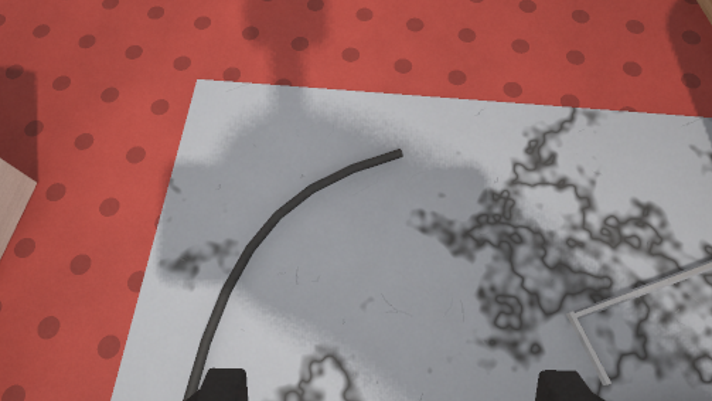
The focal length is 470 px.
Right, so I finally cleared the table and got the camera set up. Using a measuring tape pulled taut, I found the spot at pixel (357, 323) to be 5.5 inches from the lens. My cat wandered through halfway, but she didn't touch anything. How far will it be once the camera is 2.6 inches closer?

2.9 inches

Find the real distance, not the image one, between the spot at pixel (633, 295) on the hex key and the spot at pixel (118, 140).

6.9 inches

